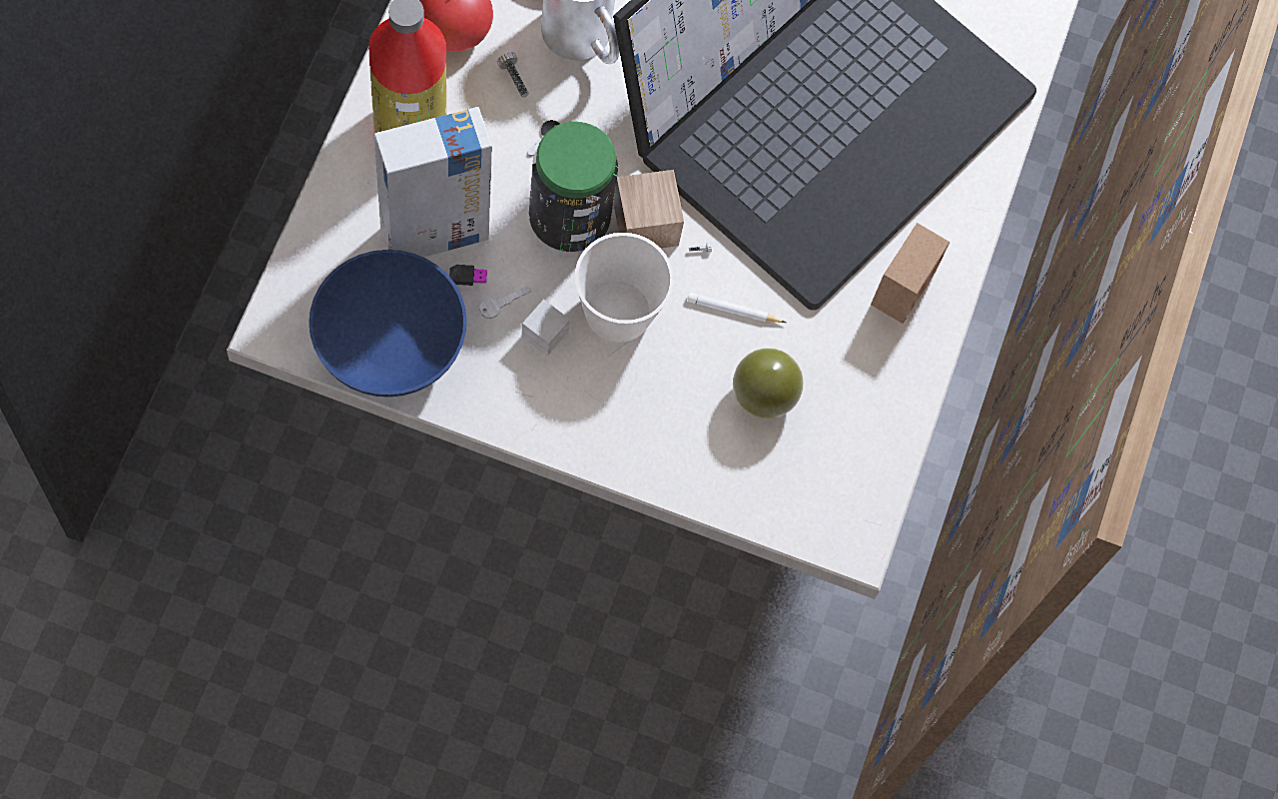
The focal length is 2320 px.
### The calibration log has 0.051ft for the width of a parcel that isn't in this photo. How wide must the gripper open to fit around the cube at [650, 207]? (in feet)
0.2ft

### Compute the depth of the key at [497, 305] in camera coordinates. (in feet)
7ft

